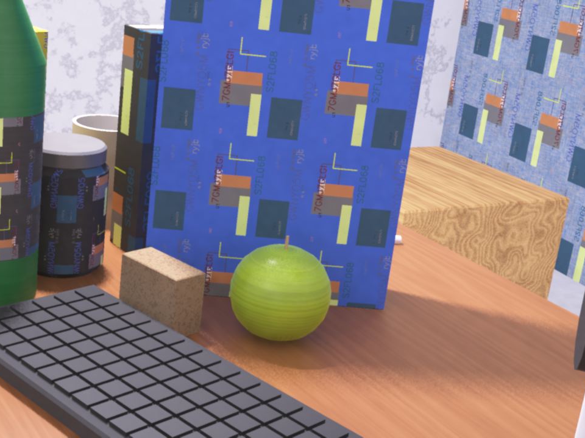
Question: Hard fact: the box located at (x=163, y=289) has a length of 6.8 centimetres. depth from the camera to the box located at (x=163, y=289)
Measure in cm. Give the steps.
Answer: Real span ≈ 6.8 cm (given)
Edges: (121, 269), (202, 307)
Span in pixels = sqrt((202 - 121)^2 + (307 - 269)^2) = 89 px
Focal length ≈ 980 px
Distance from the camera = focal length * real span / span in pixels = 980 * 6.8 / 89 = 74.9 cm
